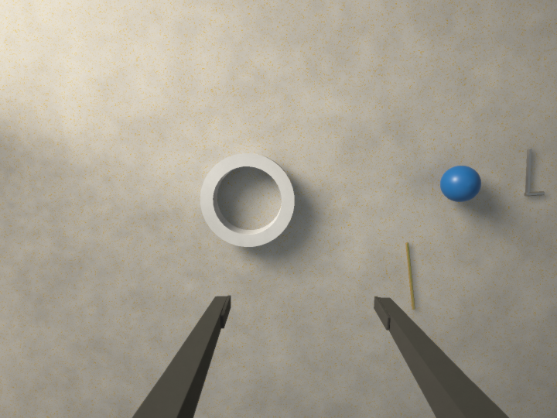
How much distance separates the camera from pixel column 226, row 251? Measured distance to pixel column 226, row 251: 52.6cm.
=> It's 52.6cm away.
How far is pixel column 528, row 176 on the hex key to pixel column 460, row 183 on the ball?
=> It comes to 12.5cm.
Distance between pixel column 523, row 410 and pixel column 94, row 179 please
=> I get 76.6cm.
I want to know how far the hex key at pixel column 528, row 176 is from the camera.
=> Depth: 49.4cm.
